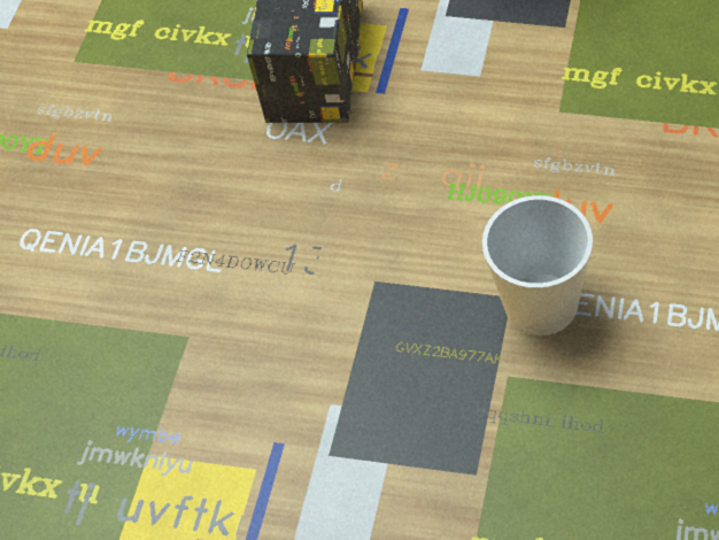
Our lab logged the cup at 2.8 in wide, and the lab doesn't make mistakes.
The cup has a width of 2.8 in.
